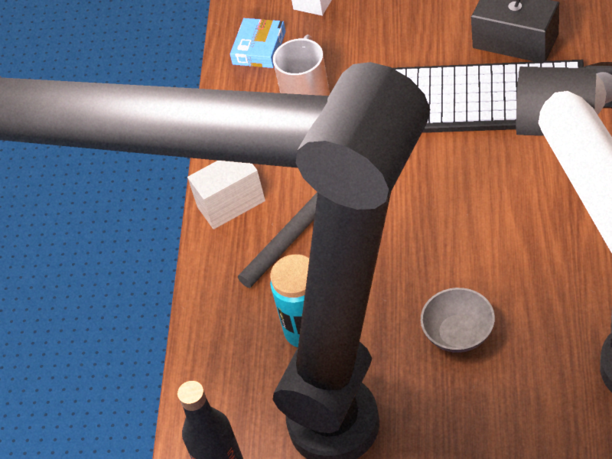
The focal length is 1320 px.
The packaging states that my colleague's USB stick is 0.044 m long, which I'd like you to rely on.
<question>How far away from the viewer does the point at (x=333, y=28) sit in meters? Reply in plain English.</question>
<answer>Seen from the camera, the point at (x=333, y=28) lies at a depth of 2.18 m.</answer>
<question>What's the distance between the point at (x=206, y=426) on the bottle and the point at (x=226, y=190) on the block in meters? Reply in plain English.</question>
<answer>The 3D distance between the point at (x=206, y=426) on the bottle and the point at (x=226, y=190) on the block comes to 0.46 m.</answer>
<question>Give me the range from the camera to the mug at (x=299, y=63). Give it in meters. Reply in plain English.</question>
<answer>The depth of the mug at (x=299, y=63) is 2.08 m.</answer>
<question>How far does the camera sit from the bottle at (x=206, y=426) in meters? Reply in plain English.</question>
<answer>In camera coordinates, the bottle at (x=206, y=426) has a depth of 1.56 m.</answer>
